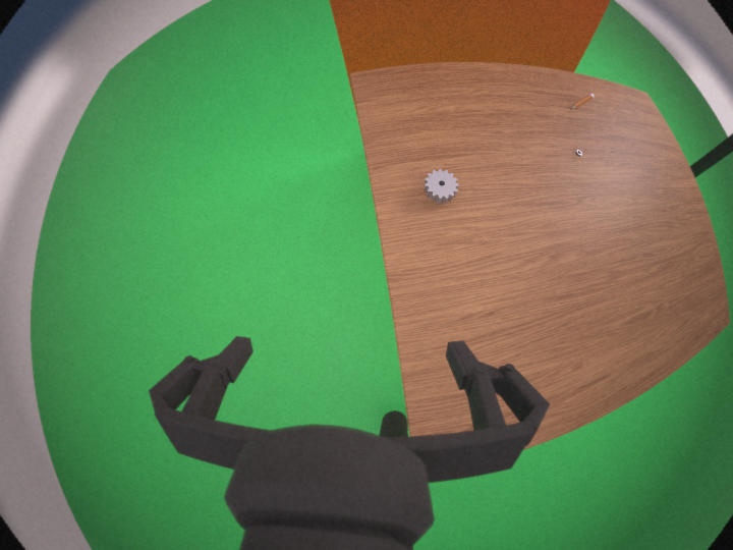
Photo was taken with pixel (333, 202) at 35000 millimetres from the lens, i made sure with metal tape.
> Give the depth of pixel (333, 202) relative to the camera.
Roughly 1057 millimetres. The 35000 millimetres figure must have the wrong number or unit.
